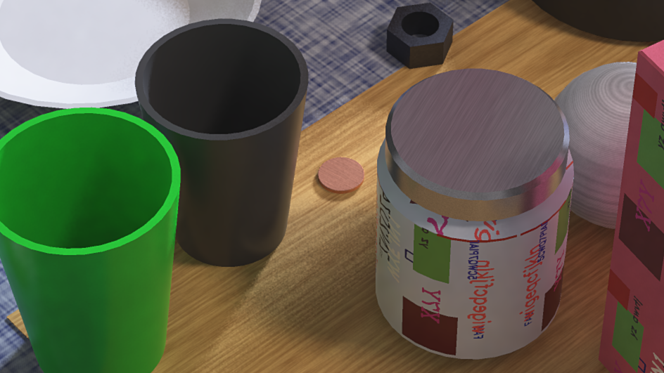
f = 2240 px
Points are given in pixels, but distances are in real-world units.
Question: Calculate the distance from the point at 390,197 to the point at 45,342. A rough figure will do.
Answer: 14 cm

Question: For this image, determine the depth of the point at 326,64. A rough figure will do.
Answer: 97 cm

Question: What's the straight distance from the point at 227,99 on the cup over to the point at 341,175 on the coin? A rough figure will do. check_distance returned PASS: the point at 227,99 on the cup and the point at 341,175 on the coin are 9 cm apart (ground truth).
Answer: 9 cm

